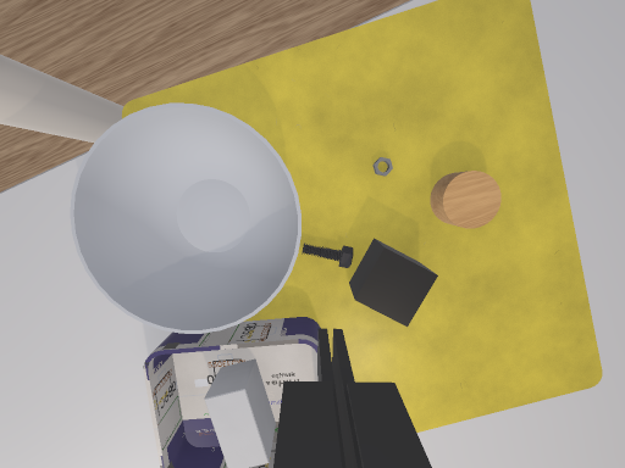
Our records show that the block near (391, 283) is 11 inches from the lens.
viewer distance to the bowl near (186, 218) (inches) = 13
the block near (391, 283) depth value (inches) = 11
